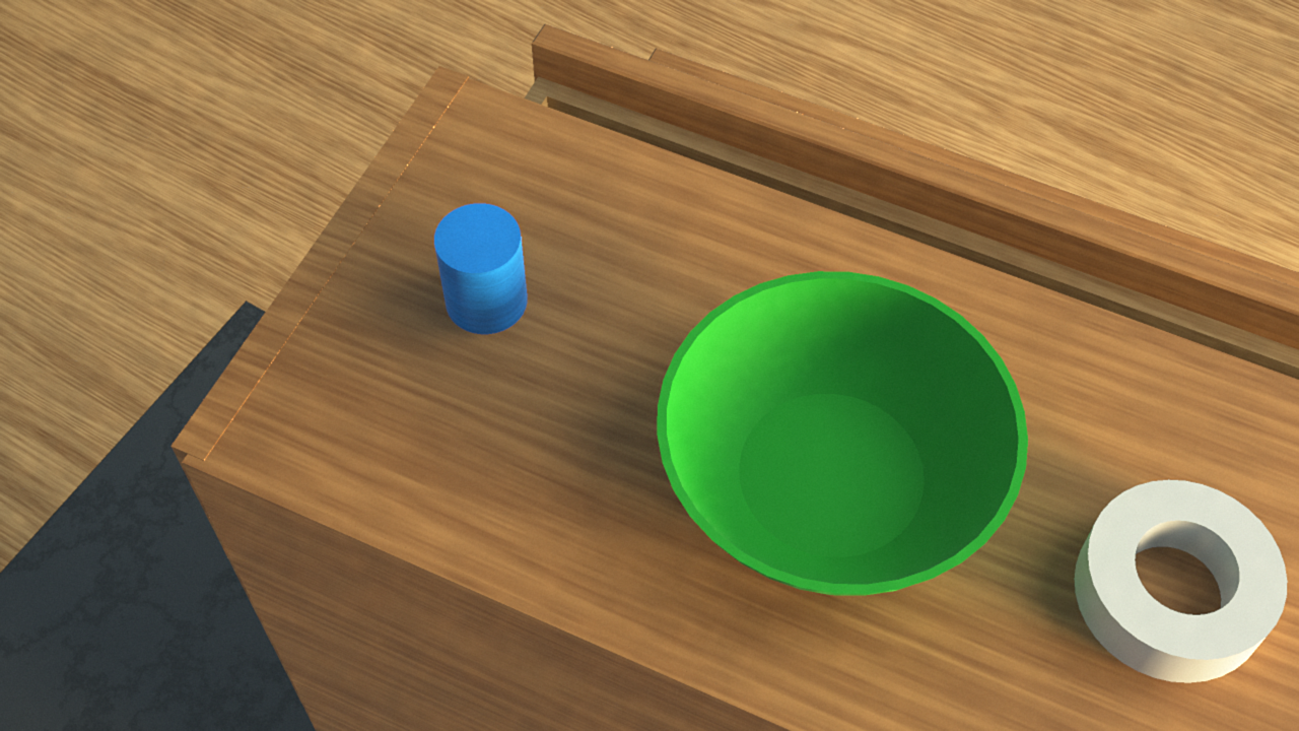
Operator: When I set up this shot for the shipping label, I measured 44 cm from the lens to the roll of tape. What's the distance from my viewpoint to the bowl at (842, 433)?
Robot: 46.6 cm
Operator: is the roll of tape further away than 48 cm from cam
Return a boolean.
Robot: False
